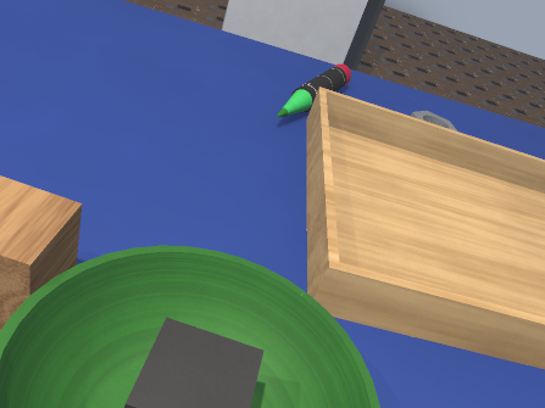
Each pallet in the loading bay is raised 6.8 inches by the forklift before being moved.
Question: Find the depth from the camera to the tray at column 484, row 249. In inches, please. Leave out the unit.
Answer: 11.2

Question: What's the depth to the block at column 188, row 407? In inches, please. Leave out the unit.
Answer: 4.9

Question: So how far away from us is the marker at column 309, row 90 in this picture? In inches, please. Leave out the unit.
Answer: 13.9

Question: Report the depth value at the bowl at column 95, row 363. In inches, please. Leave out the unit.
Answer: 6.1

